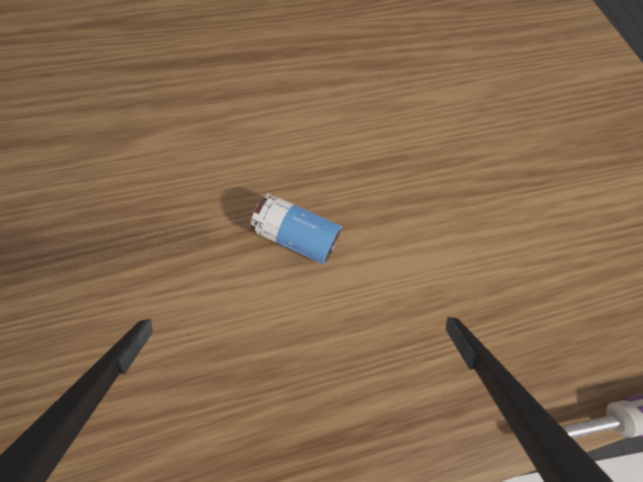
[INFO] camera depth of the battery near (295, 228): 216 mm
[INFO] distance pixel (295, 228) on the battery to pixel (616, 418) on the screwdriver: 201 mm
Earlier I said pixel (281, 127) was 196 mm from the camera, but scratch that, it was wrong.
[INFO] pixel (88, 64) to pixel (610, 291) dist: 407 mm
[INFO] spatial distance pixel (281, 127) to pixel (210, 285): 129 mm
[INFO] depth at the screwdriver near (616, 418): 198 mm
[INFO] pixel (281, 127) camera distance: 275 mm
